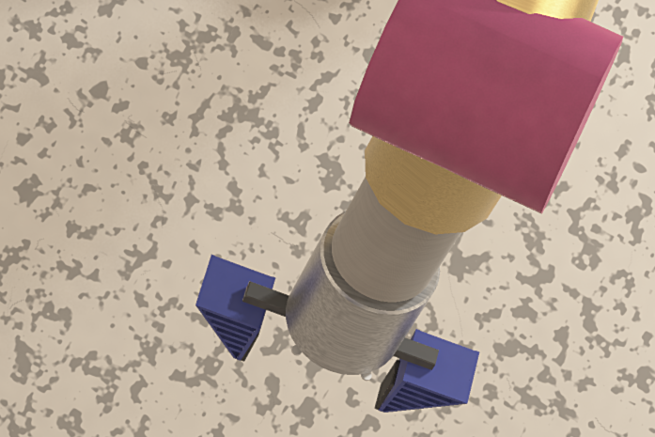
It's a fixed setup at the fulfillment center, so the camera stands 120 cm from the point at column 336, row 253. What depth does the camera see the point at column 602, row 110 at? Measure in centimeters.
173 cm.
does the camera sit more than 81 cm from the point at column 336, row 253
yep
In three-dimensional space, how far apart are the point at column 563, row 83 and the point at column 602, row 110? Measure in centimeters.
I get 67 cm.
